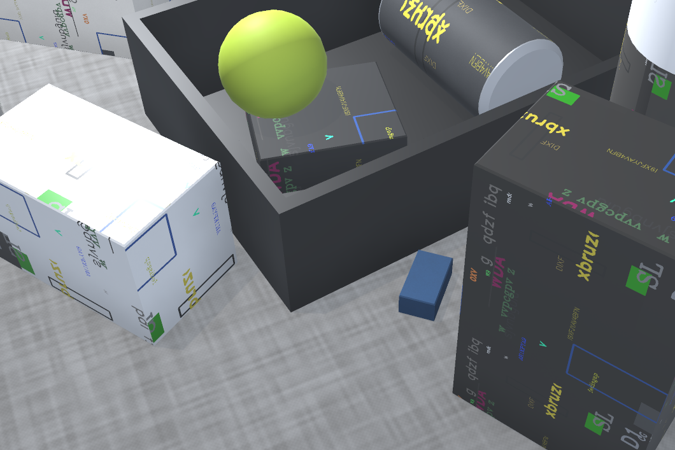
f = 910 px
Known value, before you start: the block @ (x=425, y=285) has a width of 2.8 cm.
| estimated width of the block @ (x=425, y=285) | 2.8 cm |
